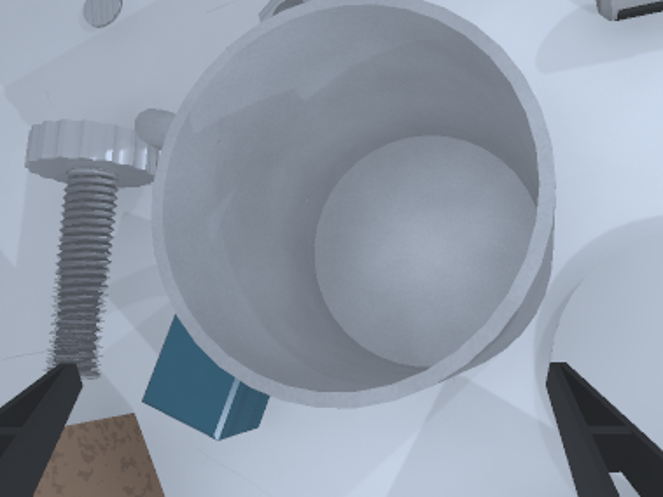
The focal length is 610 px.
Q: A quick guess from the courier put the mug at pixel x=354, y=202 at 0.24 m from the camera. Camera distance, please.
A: 0.227 m
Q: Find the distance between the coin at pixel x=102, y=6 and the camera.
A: 0.285 m
